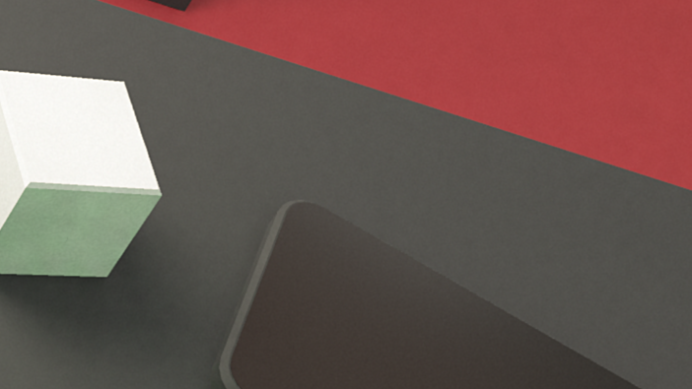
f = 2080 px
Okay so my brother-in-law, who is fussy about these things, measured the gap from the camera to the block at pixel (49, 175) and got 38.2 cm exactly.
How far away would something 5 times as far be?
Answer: That would be 191 cm.
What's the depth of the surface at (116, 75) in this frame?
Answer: The distance from the camera to the surface at (116, 75) is 45 cm.
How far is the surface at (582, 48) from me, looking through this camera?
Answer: The surface at (582, 48) sits 184.4 cm from the camera.
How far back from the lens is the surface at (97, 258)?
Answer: The camera is separated from the surface at (97, 258) by 40.4 cm.
